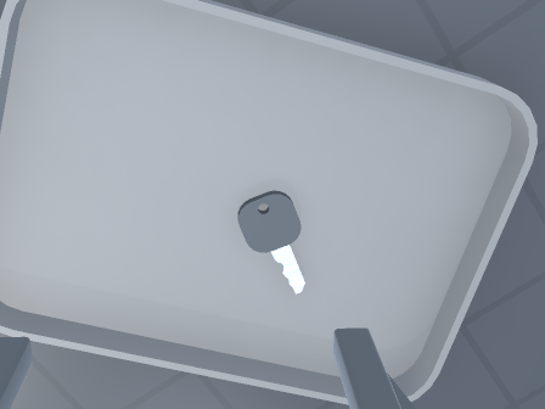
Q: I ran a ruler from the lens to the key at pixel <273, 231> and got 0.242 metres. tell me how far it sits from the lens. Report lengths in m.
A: It's 0.242 metres away.
